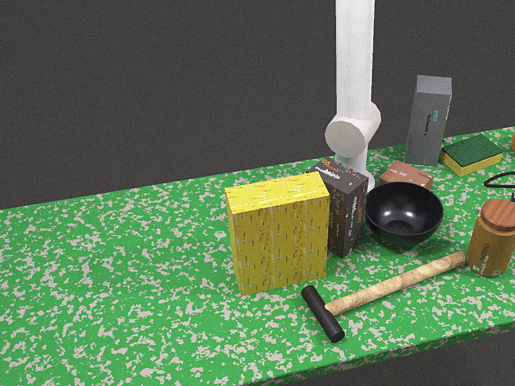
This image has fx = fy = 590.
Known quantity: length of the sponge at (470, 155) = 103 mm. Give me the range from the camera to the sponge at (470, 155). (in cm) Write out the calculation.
Actual size = 10.3 cm (your figure)
Endpoints: (445, 163), (496, 145)
Apparent size = sqrt((496 - 445)**2 + (163 - 145)**2) = 54 px
Depth = focal length * actual size / apparent size = 590 * 10.3 / 54 = 112.5 cm
